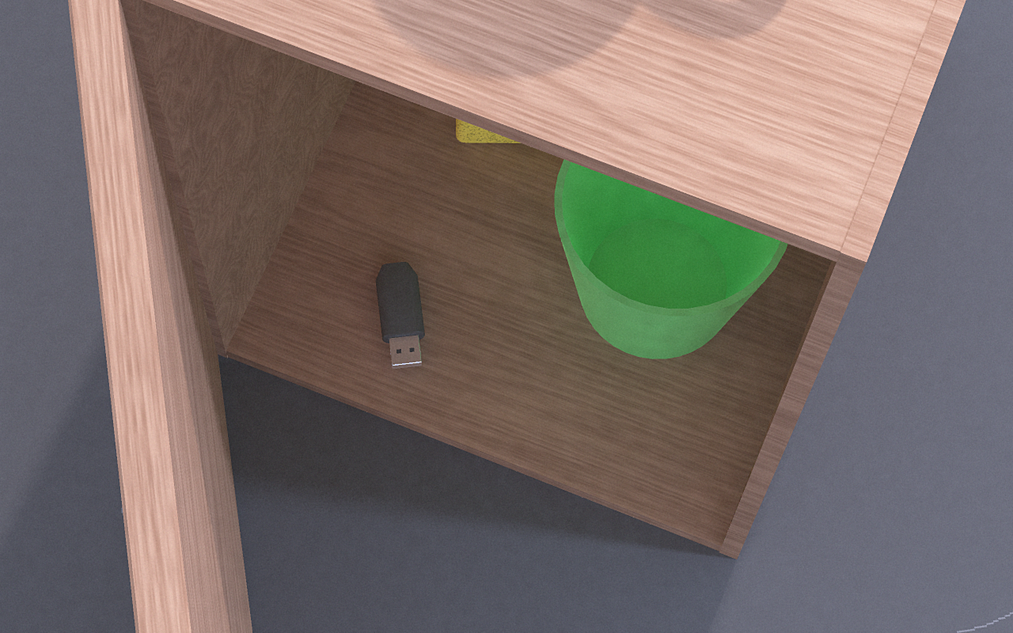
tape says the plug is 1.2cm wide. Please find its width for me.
1.2cm
